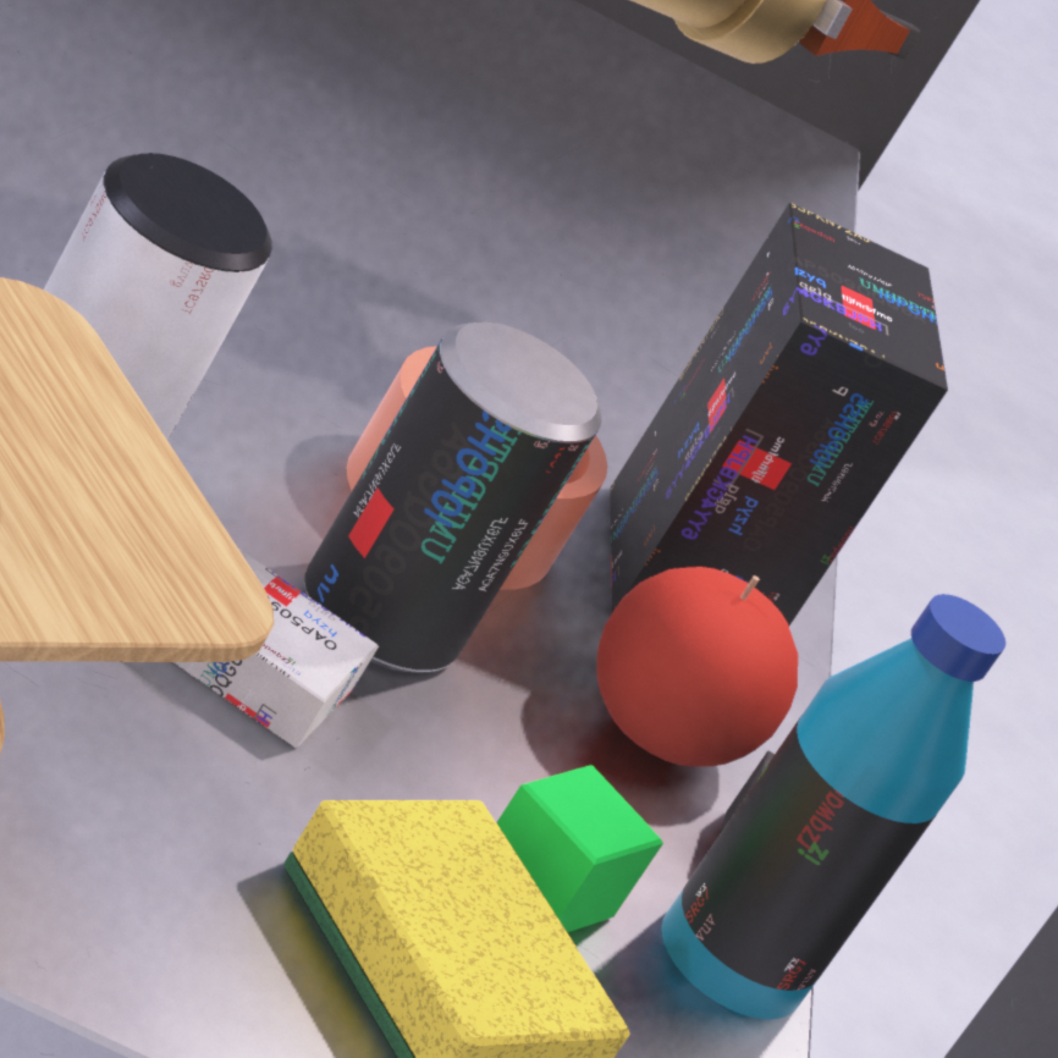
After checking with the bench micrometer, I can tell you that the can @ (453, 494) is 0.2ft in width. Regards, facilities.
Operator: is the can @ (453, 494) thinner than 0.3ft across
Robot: yes
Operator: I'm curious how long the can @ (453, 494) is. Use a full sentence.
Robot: The overall length of the can @ (453, 494) works out to 0.4ft.
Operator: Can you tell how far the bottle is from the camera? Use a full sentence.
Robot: The camera sees the bottle at a depth of 4.1ft.
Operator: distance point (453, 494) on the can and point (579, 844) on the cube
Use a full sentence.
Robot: The vector from point (453, 494) on the can to point (579, 844) on the cube has a length of 0.4ft.
